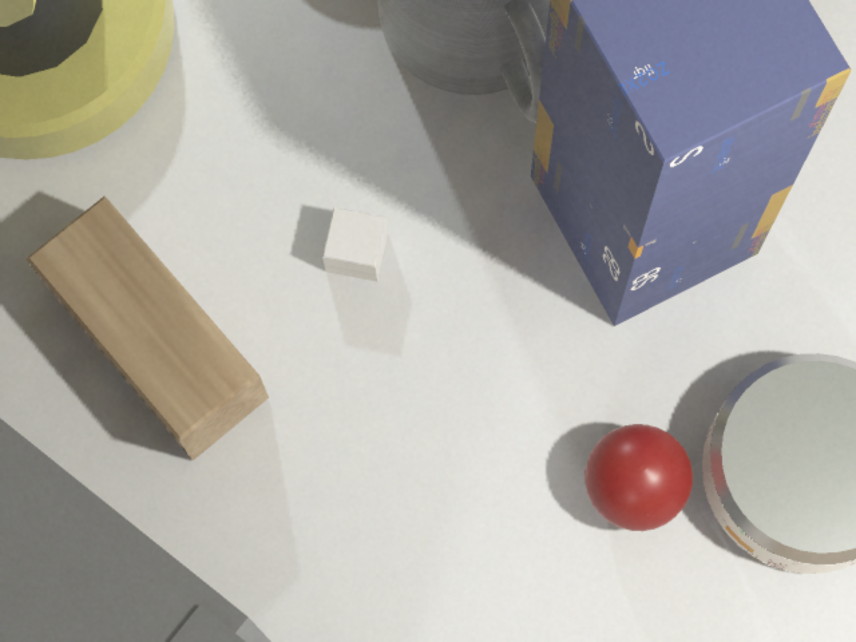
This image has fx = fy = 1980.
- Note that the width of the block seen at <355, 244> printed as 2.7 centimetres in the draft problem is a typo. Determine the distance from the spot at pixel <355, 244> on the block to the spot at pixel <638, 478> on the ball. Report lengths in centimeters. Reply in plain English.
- Straight-line distance, the spot at pixel <355, 244> on the block to the spot at pixel <638, 478> on the ball: 15.3 centimetres.
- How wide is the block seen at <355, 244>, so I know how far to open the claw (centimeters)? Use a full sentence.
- Width-wise, the block seen at <355, 244> comes in at 2.4 centimetres.
